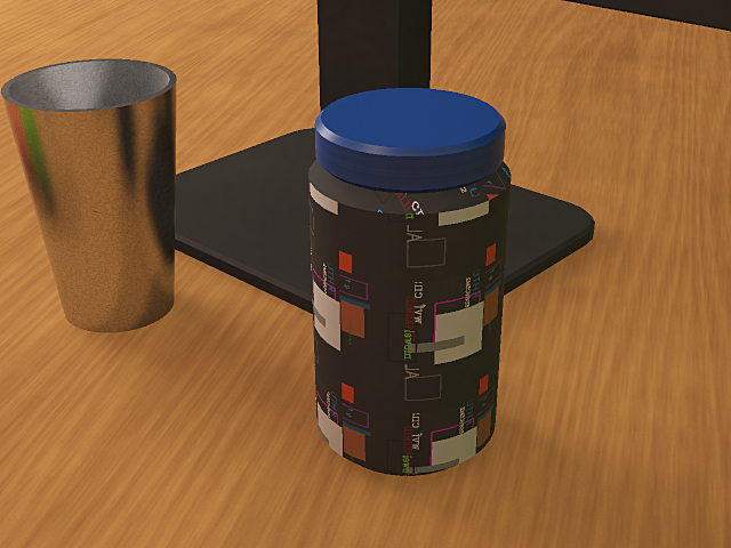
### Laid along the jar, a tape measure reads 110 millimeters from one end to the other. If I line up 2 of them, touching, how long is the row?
220 millimeters

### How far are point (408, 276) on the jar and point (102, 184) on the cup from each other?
128 millimeters

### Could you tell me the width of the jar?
53 millimeters

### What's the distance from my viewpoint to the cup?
346 millimeters

